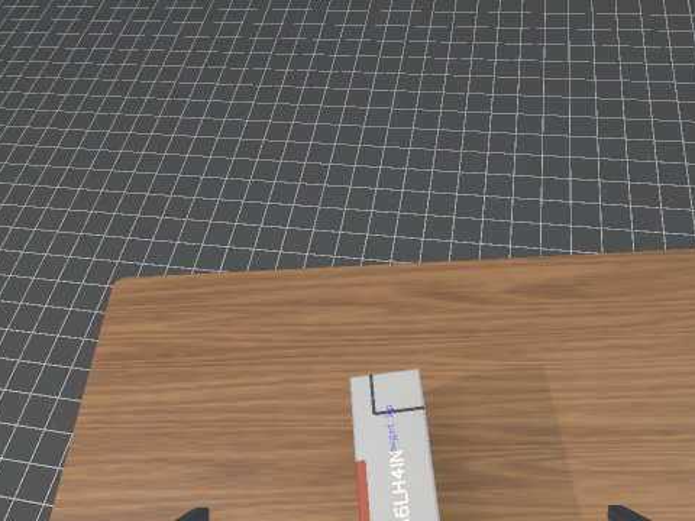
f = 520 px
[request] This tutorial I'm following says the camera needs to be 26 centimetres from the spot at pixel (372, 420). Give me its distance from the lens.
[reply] 23 centimetres
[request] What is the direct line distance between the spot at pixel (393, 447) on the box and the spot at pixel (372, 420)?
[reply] 1.5 centimetres
